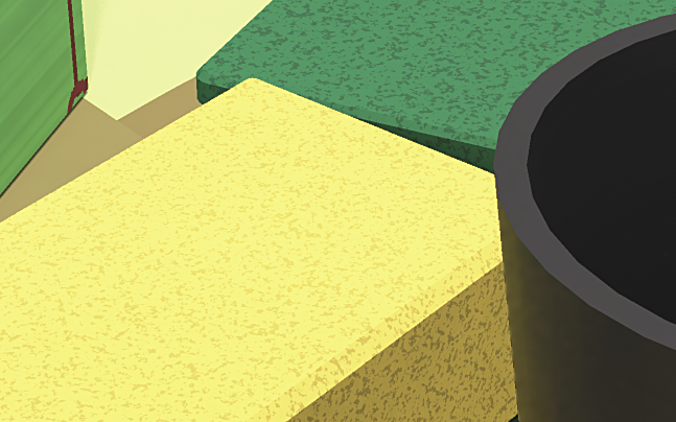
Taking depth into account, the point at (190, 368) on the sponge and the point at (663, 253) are 6.3cm apart.
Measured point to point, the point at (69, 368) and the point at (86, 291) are 1.6cm apart.
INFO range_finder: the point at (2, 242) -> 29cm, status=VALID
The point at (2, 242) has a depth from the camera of 29cm.
